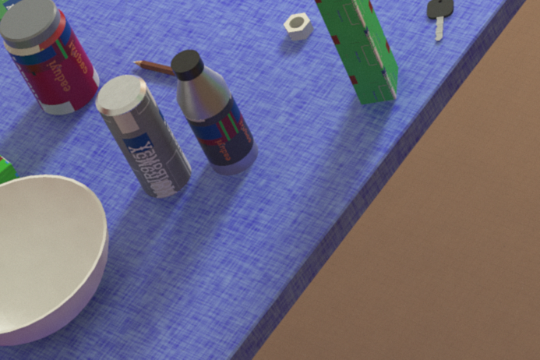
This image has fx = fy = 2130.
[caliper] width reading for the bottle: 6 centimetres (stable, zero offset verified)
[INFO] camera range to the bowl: 260 centimetres
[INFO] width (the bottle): 6 centimetres
